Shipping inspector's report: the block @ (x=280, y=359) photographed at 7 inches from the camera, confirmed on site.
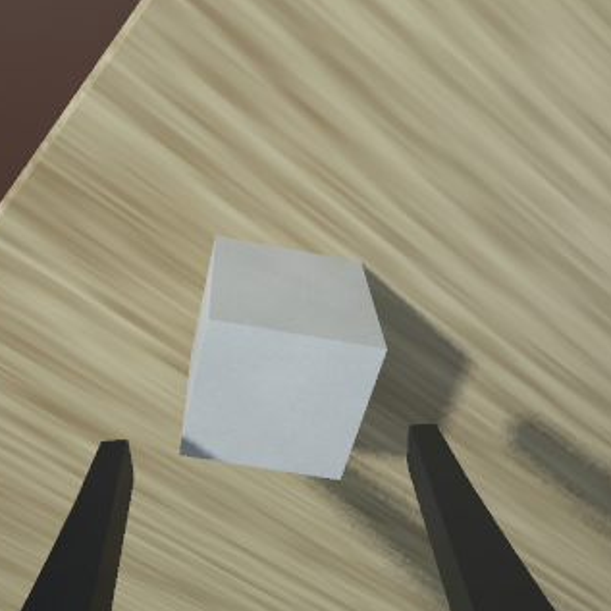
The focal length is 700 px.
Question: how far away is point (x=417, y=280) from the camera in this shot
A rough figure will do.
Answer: ~9 inches

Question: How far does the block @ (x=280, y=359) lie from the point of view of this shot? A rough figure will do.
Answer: 7 inches

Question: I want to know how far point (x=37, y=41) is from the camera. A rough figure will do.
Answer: ~45 inches

